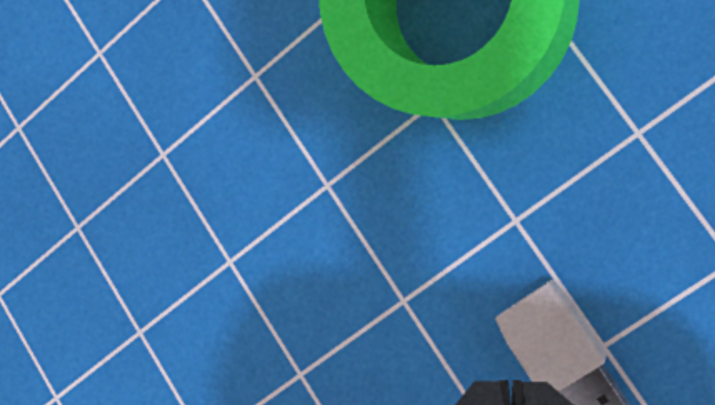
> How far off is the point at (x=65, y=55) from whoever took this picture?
Maybe 8.7 inches.
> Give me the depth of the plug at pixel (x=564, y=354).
Somewhere near 6.5 inches.
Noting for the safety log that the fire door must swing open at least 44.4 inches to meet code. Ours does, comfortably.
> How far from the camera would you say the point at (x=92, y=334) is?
Roughly 8.8 inches.
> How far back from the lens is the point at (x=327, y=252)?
Approximately 7.6 inches.
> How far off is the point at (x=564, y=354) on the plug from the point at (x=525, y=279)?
About 0.7 inches, straight-line.
